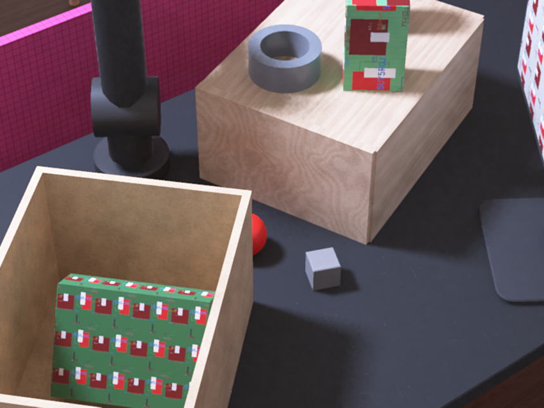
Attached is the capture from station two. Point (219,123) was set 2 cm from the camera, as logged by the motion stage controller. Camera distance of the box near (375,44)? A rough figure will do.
Roughly 1.9 m

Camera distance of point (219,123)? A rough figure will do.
It looks closer to 2 m, so I'd double-check that 2 cm.

